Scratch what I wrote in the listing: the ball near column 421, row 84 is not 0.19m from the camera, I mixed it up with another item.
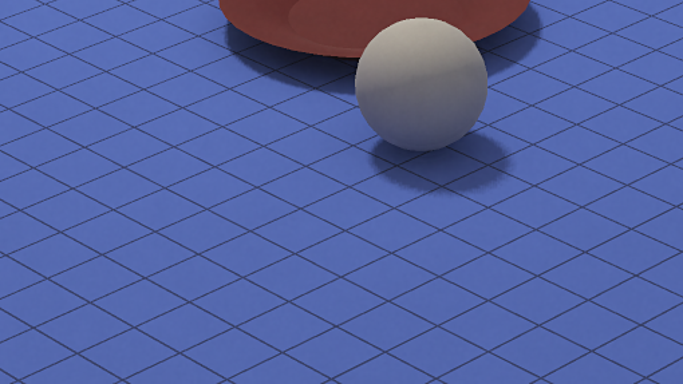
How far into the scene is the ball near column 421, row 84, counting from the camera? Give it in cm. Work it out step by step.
Real span ≈ 5.5 cm
Opposite edges: (355, 84), (486, 84)
Apparent span = 486 - 355 = 131 px
Focal length ≈ 2870 px
Distance = focal length * real span / apparent span = 2870 * 5.5 / 131 = 120.5 cm
